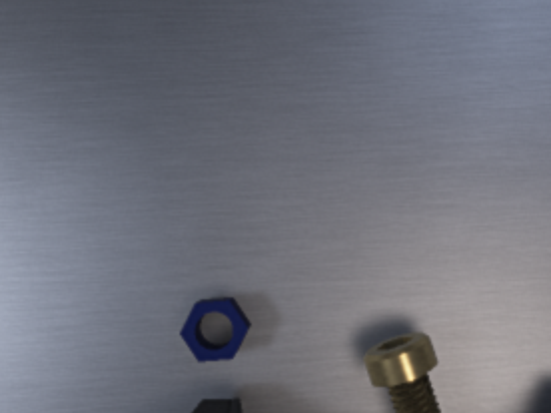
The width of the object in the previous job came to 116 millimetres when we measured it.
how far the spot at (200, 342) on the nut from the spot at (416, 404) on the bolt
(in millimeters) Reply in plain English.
About 49 millimetres apart.

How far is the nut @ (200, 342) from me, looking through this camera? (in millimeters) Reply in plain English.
It's 145 millimetres away.

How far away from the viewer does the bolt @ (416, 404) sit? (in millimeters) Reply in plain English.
Estimated at 134 millimetres.

